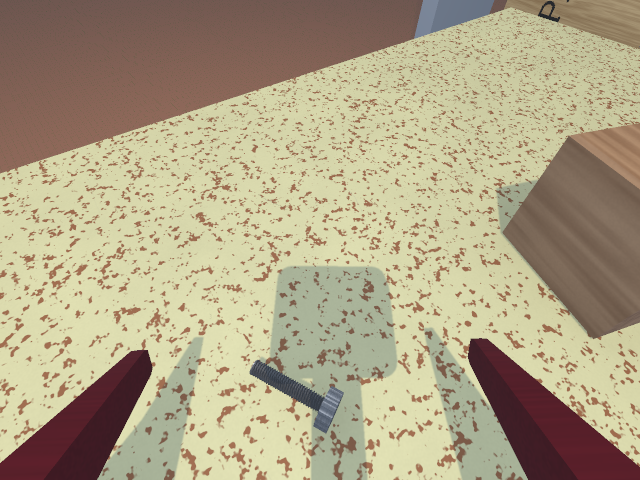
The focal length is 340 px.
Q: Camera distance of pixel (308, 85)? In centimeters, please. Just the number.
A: 23.7
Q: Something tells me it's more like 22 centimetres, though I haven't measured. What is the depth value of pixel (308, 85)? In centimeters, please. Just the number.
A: 23.7
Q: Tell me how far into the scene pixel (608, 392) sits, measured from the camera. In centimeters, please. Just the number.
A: 11.3
